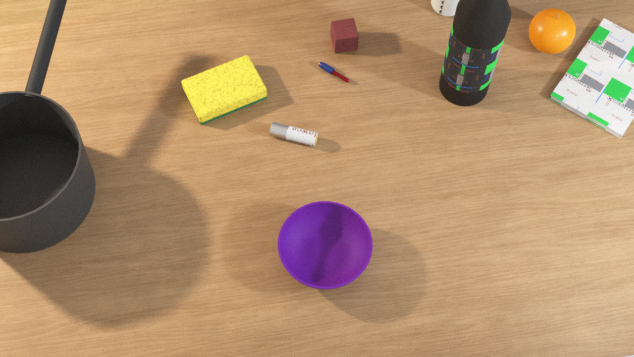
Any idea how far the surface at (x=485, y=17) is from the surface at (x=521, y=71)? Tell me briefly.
They're about 0.24 m apart.
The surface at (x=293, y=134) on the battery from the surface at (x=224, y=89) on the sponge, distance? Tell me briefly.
Straight line: 0.13 m.
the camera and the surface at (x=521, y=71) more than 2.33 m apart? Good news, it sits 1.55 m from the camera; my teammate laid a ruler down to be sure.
no
